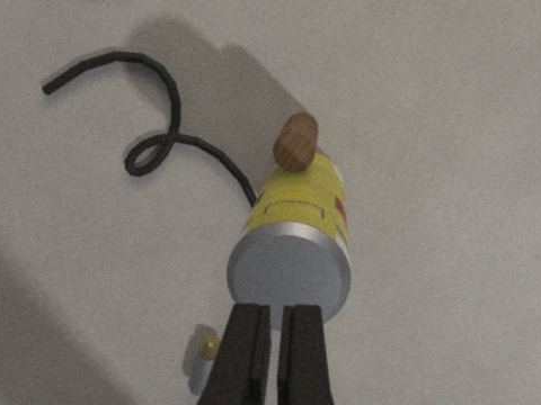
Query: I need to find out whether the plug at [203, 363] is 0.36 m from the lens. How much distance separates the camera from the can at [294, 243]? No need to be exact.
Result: Approximately 0.18 m.
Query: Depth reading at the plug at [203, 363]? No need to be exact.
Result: Approximately 0.35 m.
